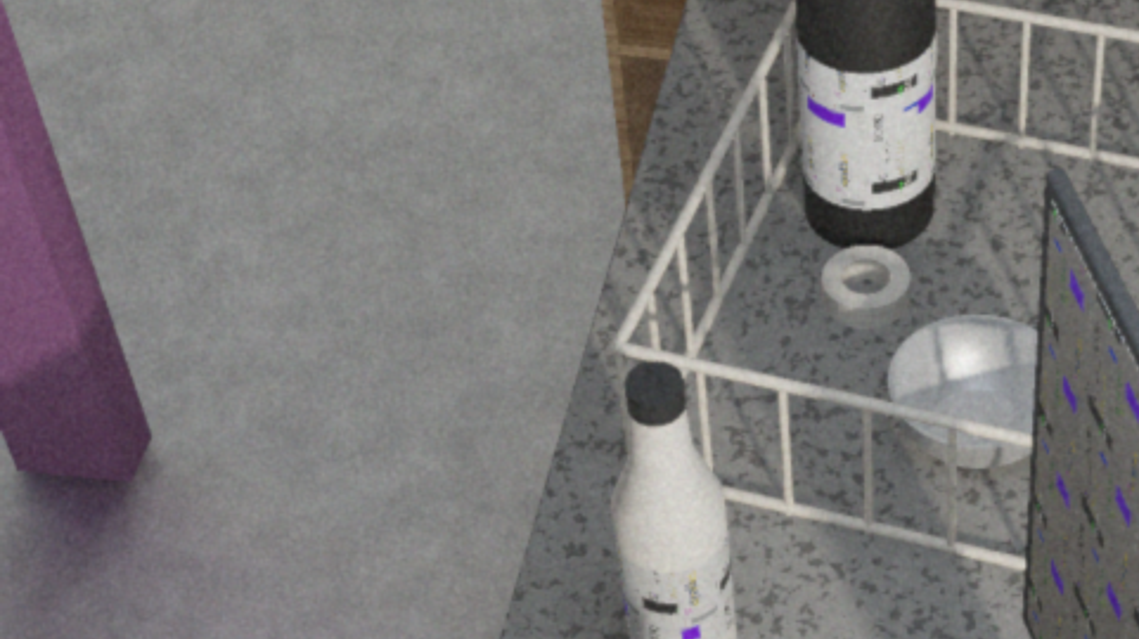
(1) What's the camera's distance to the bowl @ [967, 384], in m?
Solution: 1.48m.
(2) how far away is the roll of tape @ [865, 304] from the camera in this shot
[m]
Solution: 1.51m.
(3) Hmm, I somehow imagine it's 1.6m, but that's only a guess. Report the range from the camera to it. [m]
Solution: 1.51m.
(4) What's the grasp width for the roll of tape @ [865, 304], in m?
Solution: 0.05m.
